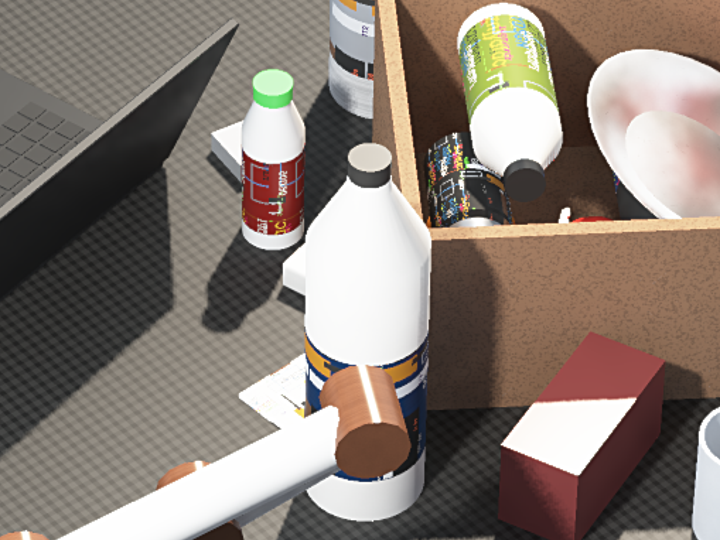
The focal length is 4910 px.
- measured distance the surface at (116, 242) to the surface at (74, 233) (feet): 0.1
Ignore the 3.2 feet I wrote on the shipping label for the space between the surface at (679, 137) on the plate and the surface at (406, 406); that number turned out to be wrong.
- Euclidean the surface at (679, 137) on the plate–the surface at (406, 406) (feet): 1.2
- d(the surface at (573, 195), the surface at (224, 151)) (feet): 0.9
